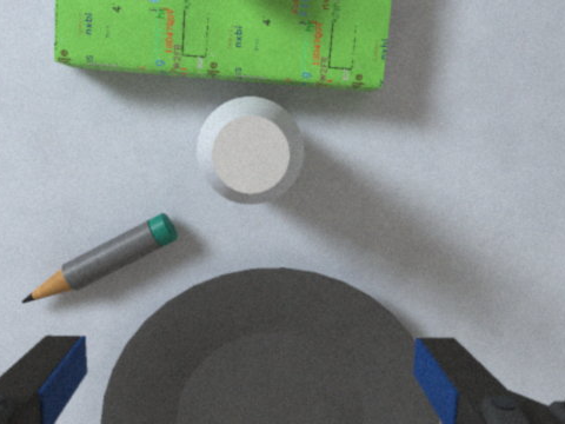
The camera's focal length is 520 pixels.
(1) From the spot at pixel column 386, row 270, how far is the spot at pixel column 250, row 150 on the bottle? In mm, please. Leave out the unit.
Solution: 168
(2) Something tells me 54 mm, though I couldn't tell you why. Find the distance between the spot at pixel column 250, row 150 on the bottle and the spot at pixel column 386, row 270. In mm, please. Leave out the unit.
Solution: 168
